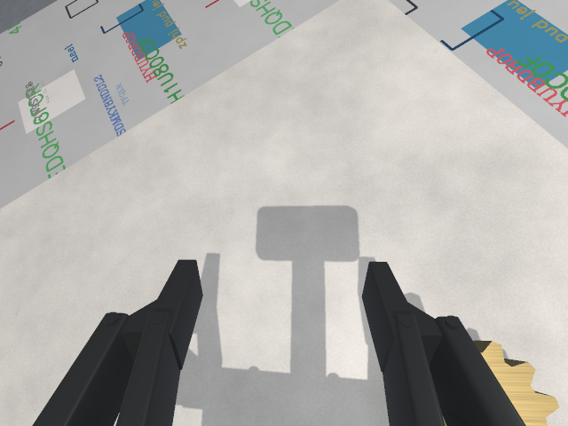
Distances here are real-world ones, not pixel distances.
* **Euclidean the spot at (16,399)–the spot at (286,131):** 207mm.
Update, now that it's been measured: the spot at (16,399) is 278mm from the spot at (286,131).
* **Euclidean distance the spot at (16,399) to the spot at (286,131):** 278mm.
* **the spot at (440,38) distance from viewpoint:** 270mm.
